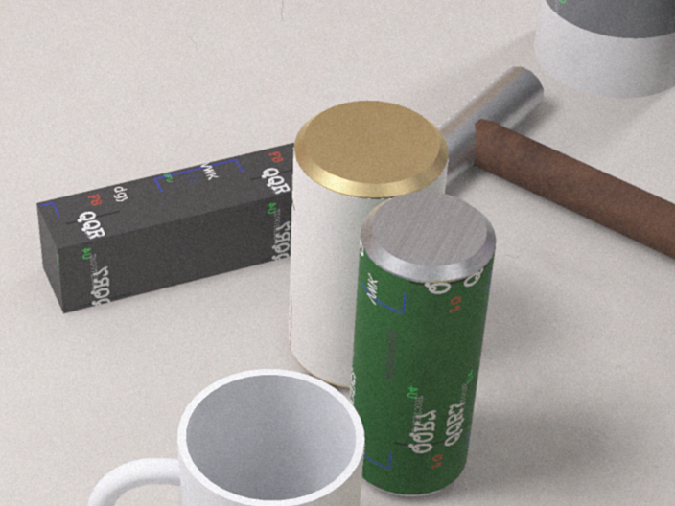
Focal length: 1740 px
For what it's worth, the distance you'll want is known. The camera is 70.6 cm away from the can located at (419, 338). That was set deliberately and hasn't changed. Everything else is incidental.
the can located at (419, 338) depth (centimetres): 70.6
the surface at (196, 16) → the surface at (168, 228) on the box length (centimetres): 24.5
